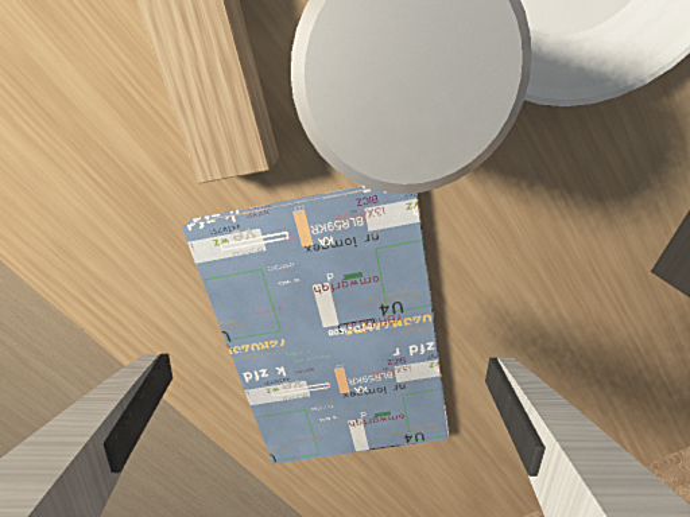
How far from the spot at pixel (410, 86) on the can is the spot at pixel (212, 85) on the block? About 118 mm
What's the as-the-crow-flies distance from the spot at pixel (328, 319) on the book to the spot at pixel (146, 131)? About 155 mm
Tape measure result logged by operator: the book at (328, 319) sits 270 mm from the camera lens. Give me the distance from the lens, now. 270 mm
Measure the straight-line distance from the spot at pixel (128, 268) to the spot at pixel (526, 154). About 251 mm
